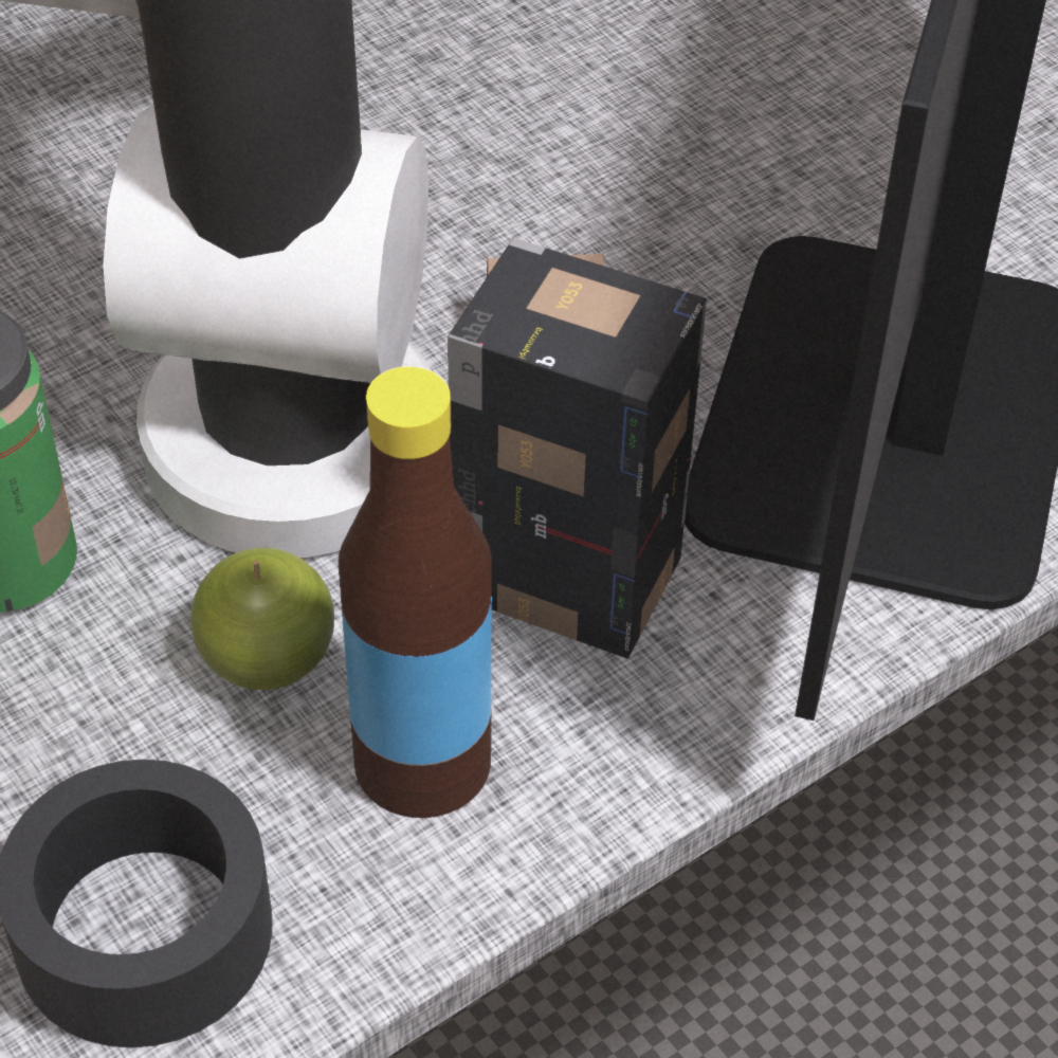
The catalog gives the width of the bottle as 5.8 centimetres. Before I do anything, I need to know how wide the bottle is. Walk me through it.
Physical size = 5.8 cm, as given
Answer: 5.8 cm
